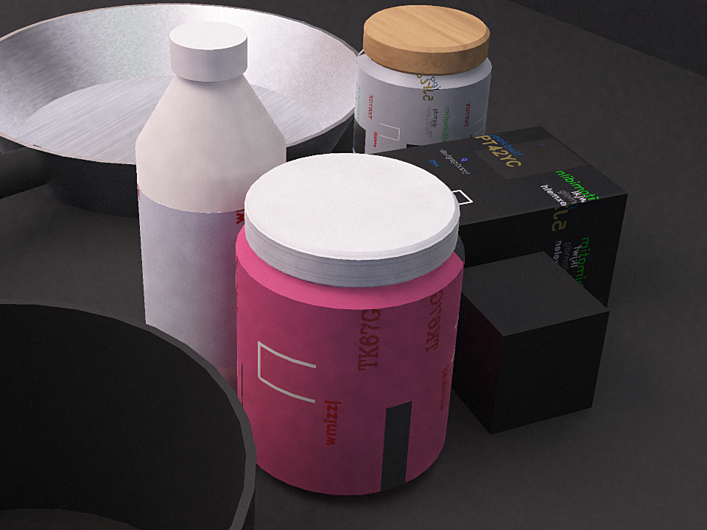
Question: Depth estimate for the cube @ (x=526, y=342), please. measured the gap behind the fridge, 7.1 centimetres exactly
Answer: 47.9 centimetres

